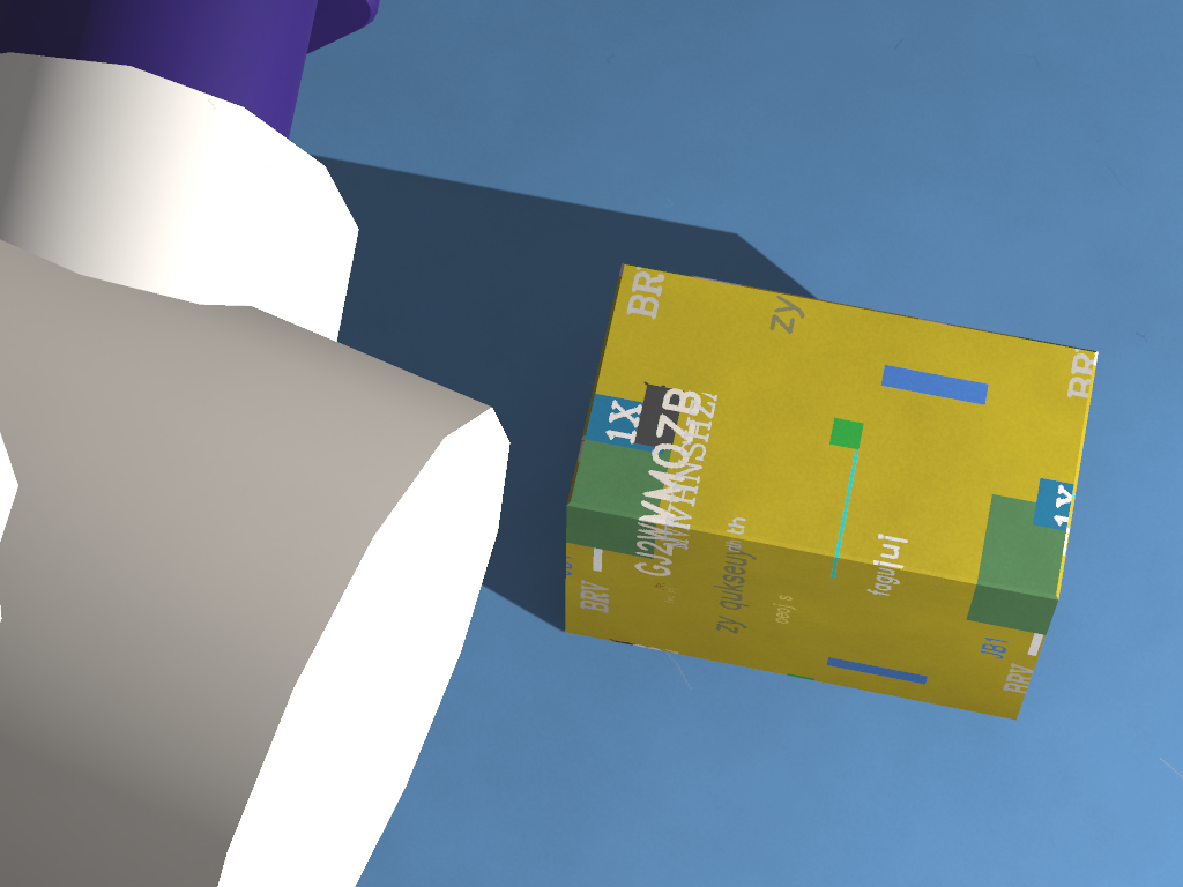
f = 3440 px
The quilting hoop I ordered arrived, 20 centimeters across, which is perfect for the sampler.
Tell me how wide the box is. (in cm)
12
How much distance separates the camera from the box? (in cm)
81
